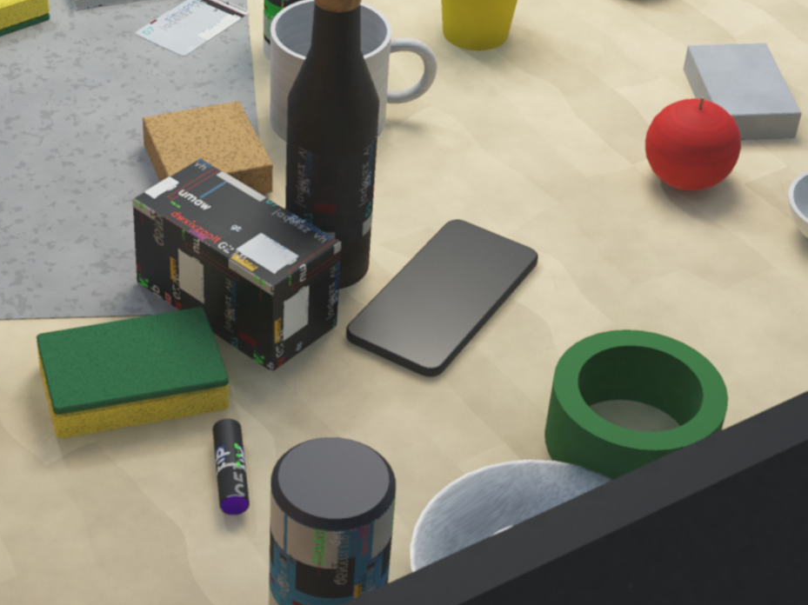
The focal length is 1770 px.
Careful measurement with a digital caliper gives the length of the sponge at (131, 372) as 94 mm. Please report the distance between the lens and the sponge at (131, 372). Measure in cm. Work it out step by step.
Real span = 9.4 cm (given)
Endpoints: (44, 386), (220, 356)
Apparent span = √((220 − 44)² + (386 − 356)²) = 179 px
Distance from the camera = focal length × real span ÷ apparent span = 1770 × 9.4 ÷ 179 = 92.9 cm
